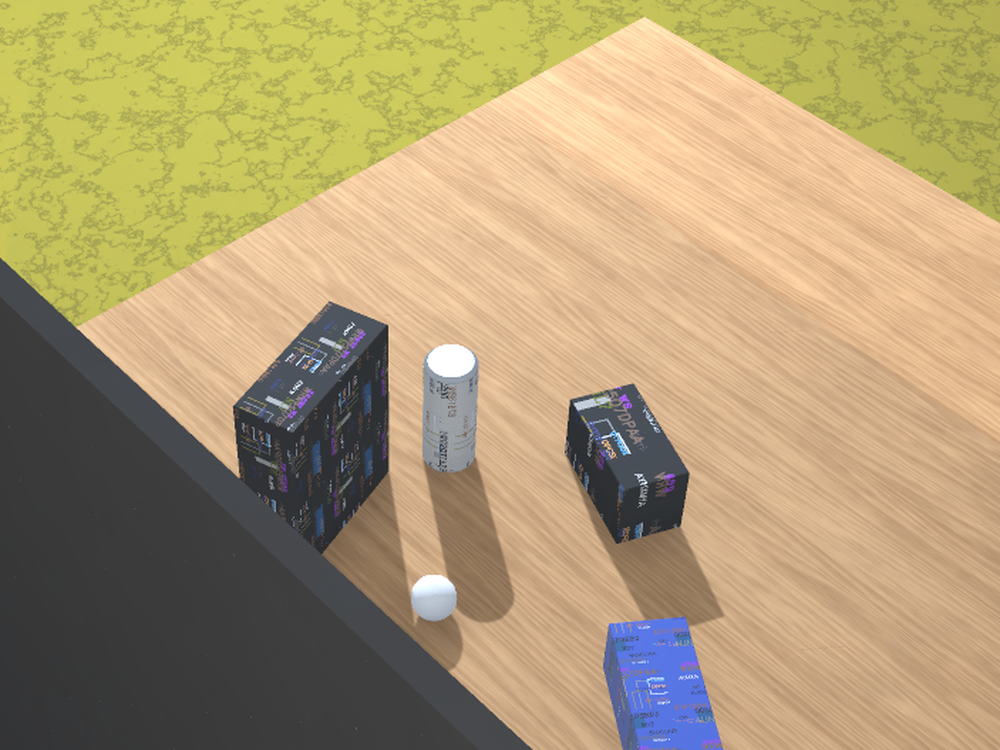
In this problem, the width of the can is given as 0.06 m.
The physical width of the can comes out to 0.06 m.
